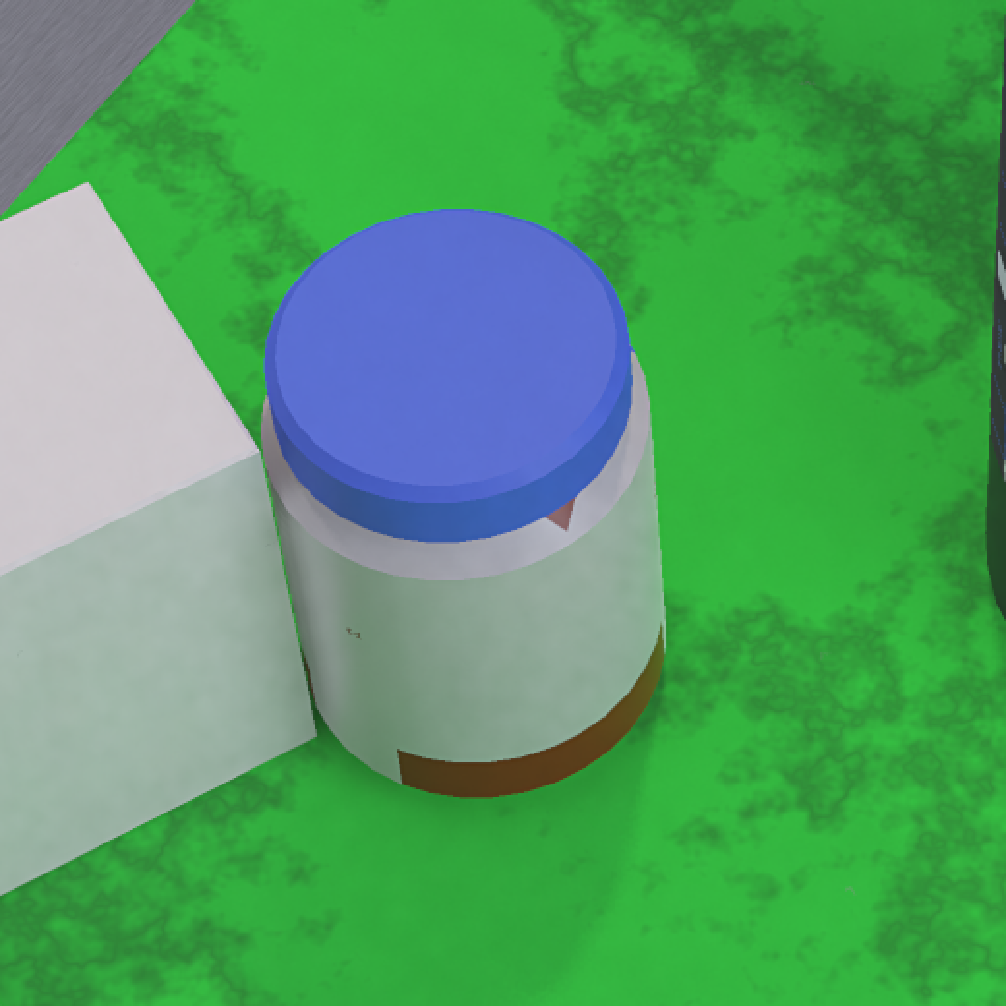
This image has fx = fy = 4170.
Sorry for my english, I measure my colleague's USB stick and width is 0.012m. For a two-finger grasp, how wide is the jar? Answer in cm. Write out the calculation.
Depth ≈ 67.6 cm
Edge pixels: (275, 516), (655, 489)
Span in pixels = √((655 − 275)² + (516 − 489)²) = 381 px
True span = depth × span in pixels / focal length = 67.6 × 381 / 4170 = 6.2 cm
